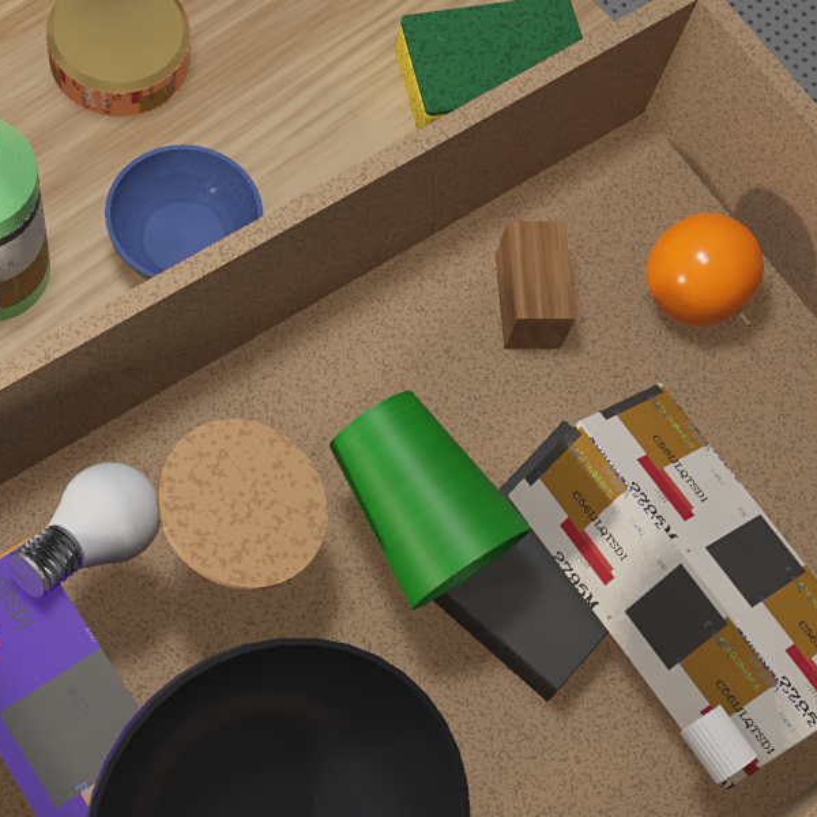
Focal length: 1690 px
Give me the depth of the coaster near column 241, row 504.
about 830 millimeters

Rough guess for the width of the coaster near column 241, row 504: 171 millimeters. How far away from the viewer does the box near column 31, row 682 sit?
about 790 millimeters

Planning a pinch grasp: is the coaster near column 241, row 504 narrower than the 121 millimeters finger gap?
yep

